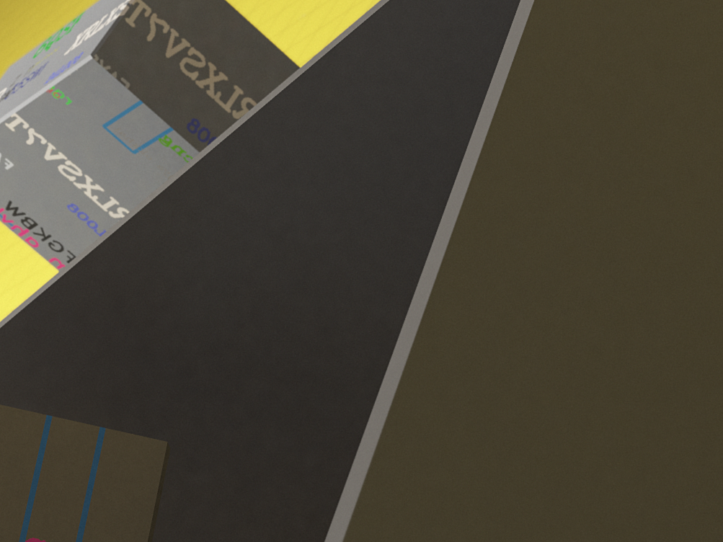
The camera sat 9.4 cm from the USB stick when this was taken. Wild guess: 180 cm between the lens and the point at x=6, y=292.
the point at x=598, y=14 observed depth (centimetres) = 41.4
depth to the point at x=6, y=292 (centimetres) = 148.7
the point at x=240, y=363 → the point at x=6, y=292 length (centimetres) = 97.4
